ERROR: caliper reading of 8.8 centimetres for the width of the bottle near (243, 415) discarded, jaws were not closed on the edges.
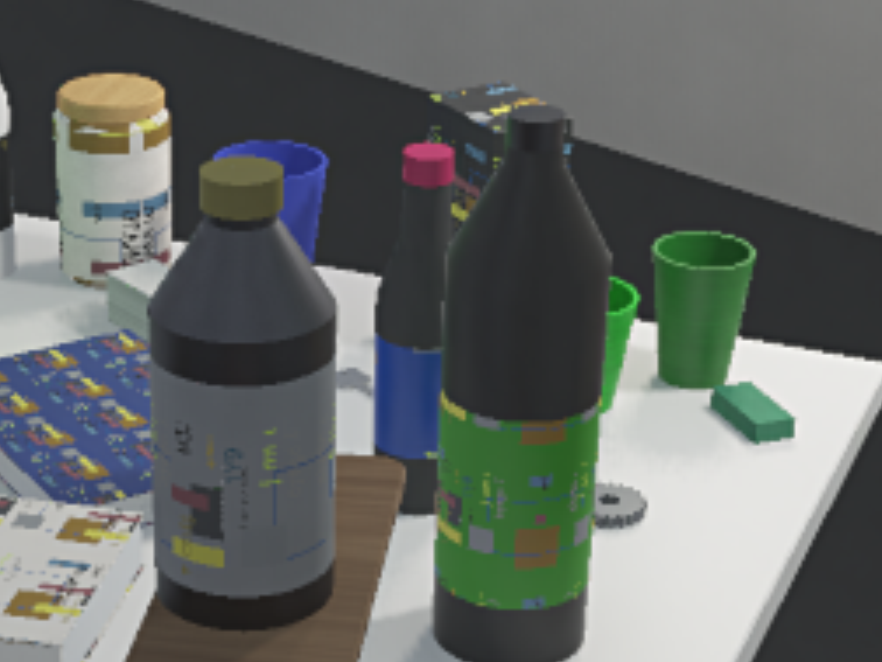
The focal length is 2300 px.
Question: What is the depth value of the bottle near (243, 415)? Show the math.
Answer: Real size ≈ 6.6 cm
Opposite edges: (152, 394), (334, 394)
Size in pixels = 334 − 152 = 182 px
Distance = focal length × real size ÷ size in pixels = 2300 × 6.6 ÷ 182 = 83.4 cm
